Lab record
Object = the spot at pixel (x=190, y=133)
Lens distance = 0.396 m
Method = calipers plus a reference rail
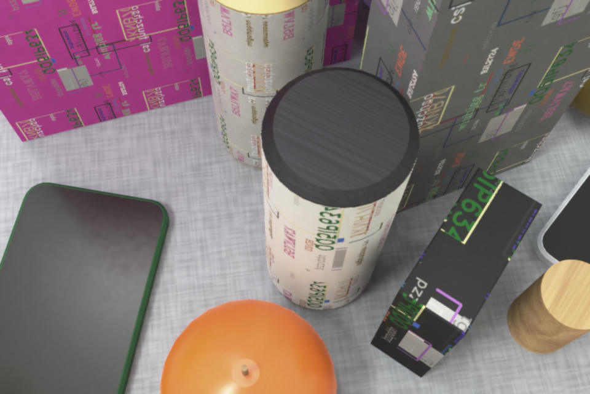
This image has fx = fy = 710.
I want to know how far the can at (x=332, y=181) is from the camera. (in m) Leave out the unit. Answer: 0.233
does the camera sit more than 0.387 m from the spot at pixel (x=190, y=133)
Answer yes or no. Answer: yes
